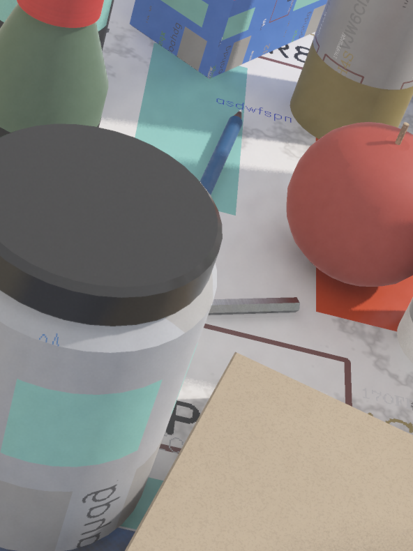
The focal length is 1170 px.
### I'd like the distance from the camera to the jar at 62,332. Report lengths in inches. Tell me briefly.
The jar at 62,332 sits about 12.6 inches away.

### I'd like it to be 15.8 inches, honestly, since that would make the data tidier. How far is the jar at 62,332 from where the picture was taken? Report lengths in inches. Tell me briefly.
I'd say 12.6 inches.

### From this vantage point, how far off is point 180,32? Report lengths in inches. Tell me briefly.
It's about 25.3 inches away.

